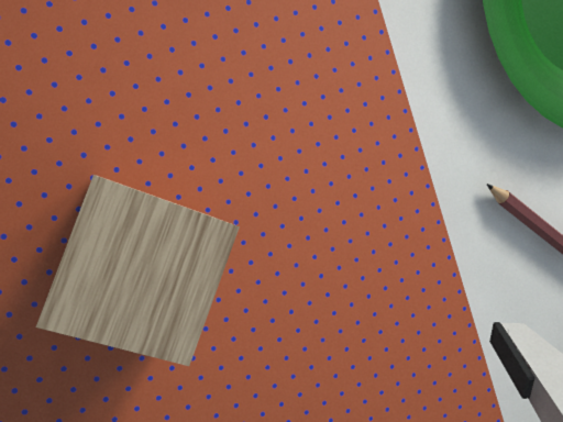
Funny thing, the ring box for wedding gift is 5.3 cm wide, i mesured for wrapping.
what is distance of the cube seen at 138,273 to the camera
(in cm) 19.2
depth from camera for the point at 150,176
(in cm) 24.5
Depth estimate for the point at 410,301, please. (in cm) 29.4
